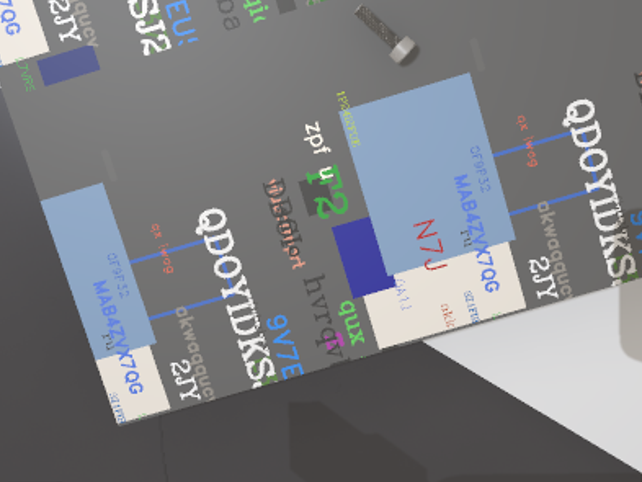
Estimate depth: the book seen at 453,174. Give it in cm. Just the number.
23.4

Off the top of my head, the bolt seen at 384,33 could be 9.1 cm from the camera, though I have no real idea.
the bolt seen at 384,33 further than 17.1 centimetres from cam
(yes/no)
yes

